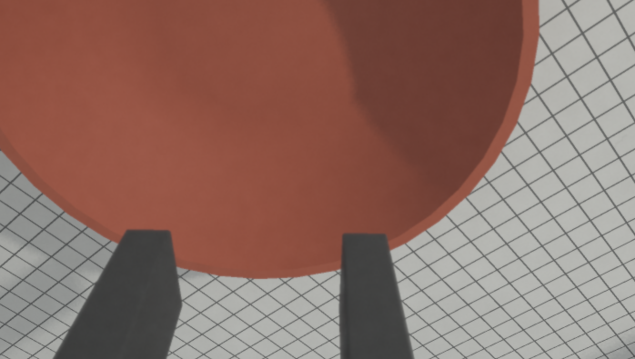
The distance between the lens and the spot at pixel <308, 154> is 152 mm.
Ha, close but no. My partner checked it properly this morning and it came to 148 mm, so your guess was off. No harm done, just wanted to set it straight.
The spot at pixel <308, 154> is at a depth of 148 mm.
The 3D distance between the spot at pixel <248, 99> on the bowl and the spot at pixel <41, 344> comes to 131 mm.
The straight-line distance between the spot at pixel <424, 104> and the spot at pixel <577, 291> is 99 mm.
